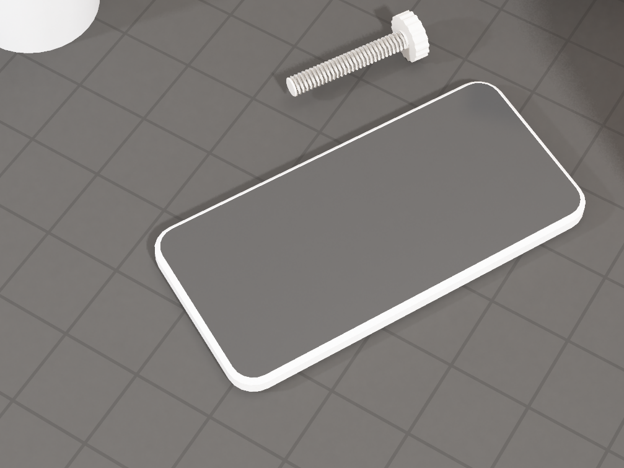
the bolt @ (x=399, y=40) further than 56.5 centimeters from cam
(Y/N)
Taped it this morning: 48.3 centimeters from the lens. N
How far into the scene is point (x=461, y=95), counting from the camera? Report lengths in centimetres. 47.7
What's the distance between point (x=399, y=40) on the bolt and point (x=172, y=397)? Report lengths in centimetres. 13.6
